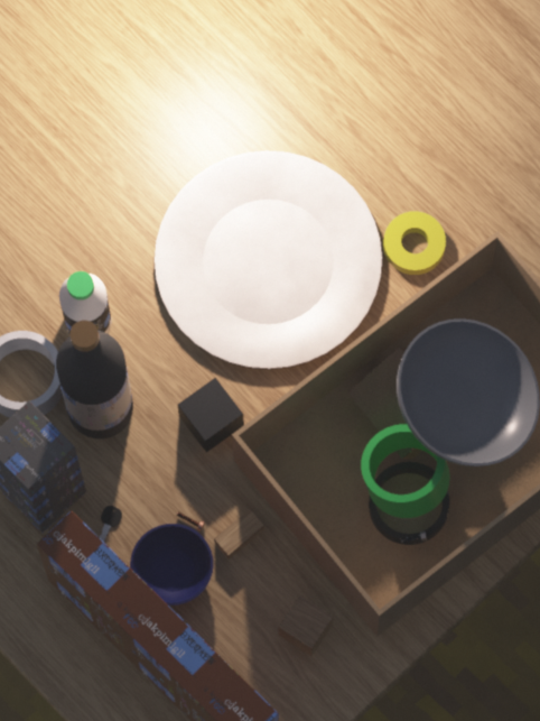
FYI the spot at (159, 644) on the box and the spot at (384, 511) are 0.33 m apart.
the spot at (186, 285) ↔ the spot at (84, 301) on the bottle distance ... 0.17 m
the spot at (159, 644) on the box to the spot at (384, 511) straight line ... 0.33 m
